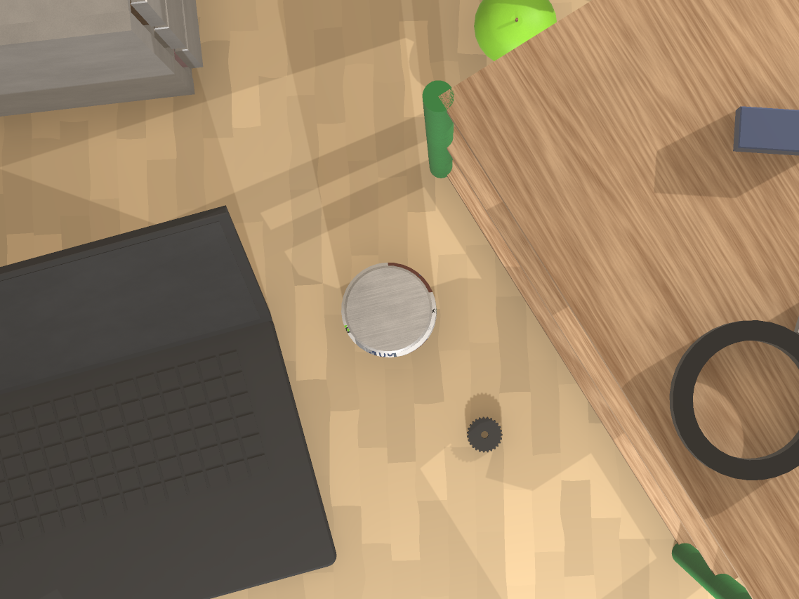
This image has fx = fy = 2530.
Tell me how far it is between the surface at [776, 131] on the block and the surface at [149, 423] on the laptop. approx. 0.82m
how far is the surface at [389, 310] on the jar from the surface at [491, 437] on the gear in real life approx. 0.19m
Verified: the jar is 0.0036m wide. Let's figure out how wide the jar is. Roughly 0.08m. The 0.0036m figure must have the wrong number or unit.
